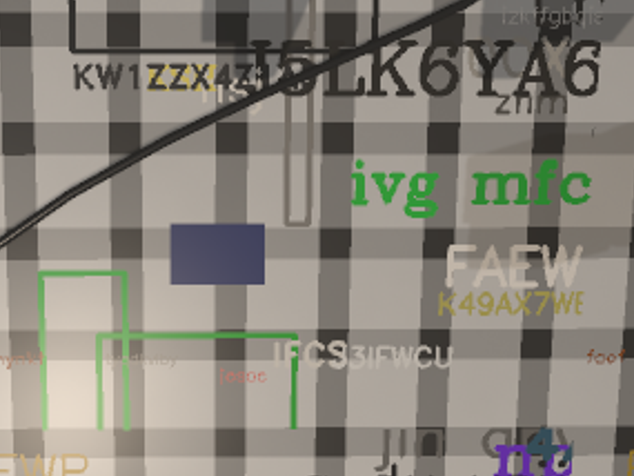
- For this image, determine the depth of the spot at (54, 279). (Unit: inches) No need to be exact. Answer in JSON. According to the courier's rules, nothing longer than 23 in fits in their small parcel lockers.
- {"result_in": 11}
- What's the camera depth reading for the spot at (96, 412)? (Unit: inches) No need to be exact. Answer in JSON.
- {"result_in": 11}
